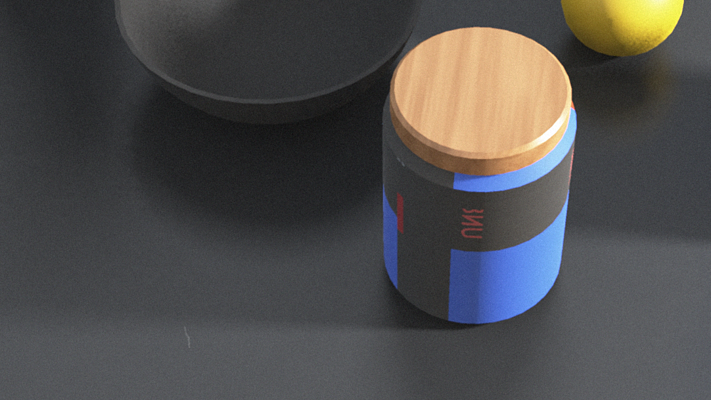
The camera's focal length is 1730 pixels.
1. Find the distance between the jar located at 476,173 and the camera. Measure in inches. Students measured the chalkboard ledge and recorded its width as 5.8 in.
30.1 in
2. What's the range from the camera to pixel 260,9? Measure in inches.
39 in
